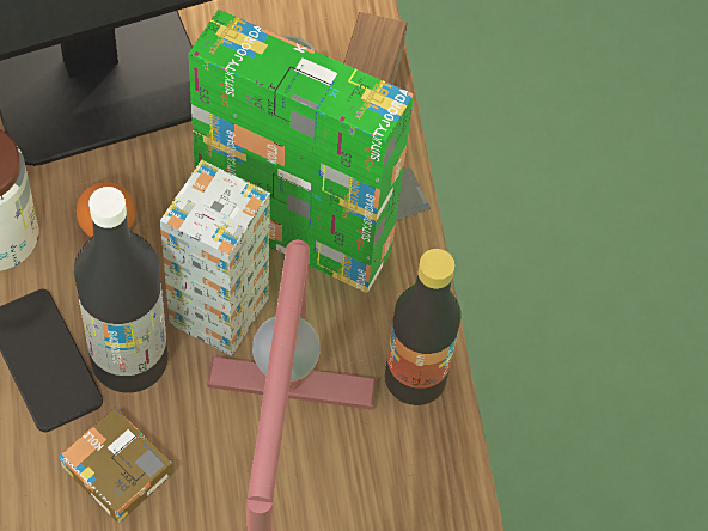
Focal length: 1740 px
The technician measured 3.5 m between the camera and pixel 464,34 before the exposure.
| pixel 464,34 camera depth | 3.5 m. |
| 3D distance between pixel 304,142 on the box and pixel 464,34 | 1.57 m. |
